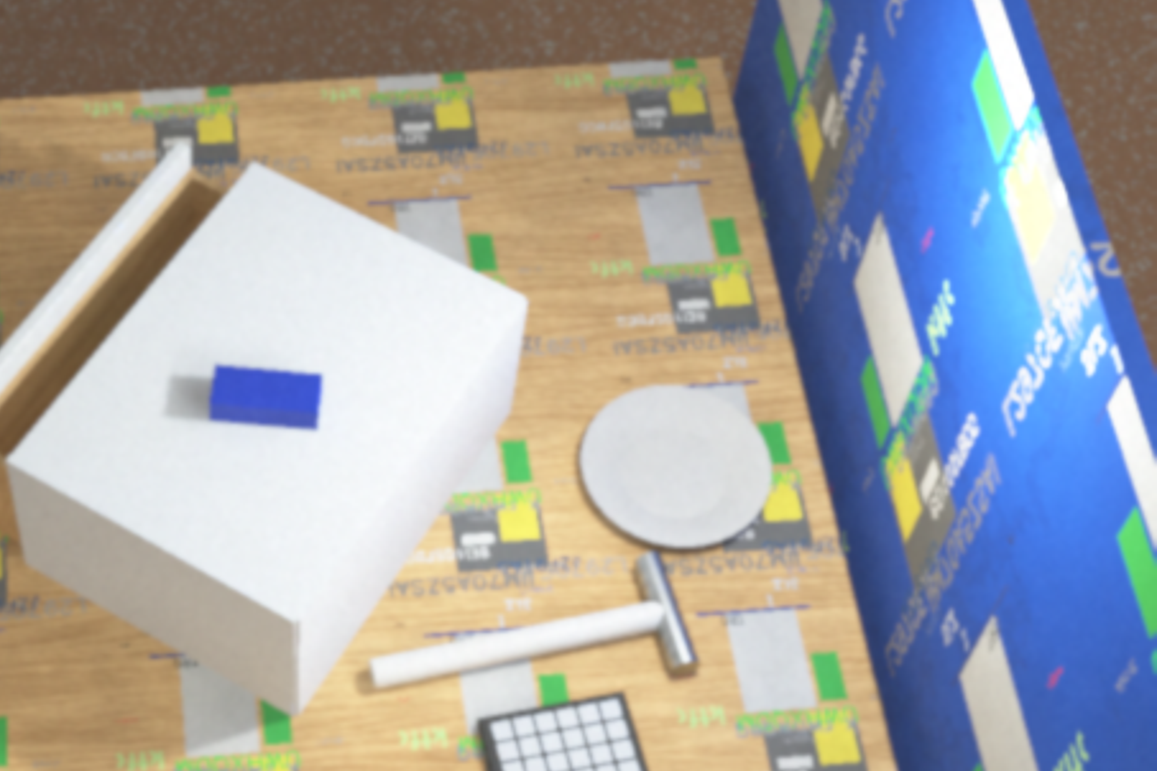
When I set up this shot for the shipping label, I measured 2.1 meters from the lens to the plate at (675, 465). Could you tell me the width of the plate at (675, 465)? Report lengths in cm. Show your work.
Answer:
Distance from the camera = 210.0 cm (your figure)
Endpoints: (583, 465), (770, 465)
Size in pixels = 770 - 583 = 187 px
Focal length ≈ 2310 px
True size = distance from the camera * size in pixels / focal length = 210.0 * 187 / 2310 = 17.0 cm
